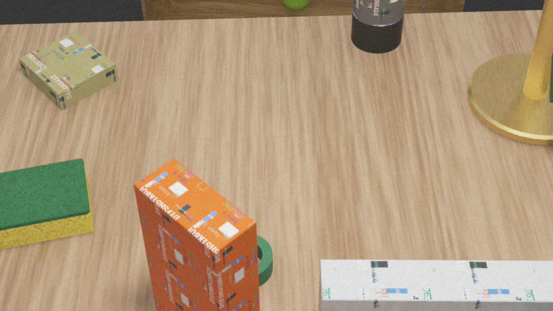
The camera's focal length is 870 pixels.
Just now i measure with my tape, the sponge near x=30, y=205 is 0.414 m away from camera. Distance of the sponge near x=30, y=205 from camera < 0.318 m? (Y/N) N
